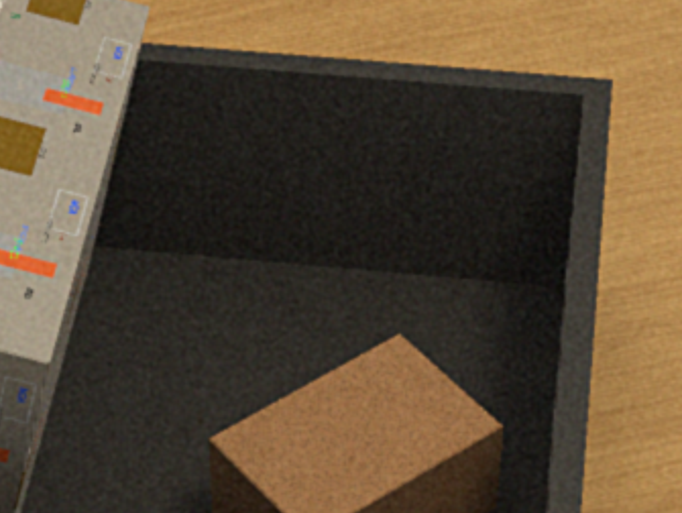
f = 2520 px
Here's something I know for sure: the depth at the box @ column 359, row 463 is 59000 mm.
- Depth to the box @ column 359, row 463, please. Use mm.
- 59000 mm can't be right. It looks like about 1039 mm.
